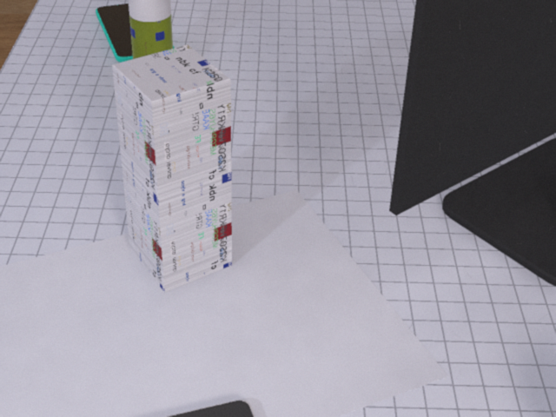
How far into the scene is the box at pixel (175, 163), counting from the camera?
Around 72.6 centimeters.

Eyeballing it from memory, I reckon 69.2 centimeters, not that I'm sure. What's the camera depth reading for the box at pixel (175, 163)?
Around 72.6 centimeters.

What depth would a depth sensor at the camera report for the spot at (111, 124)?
Around 102.2 centimeters.

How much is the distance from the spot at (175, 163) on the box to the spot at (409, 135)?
Around 19.2 centimeters.

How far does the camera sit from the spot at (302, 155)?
Around 98.2 centimeters.

